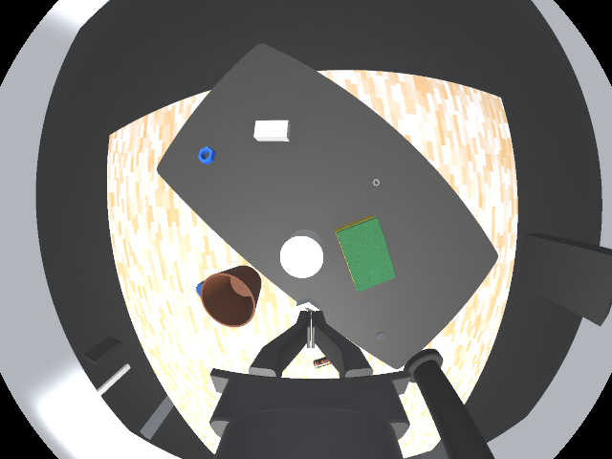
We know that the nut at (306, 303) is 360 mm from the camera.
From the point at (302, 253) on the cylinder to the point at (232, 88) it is 354 mm.
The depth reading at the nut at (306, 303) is 360 mm.
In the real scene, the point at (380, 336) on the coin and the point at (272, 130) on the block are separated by 446 mm, point to point.
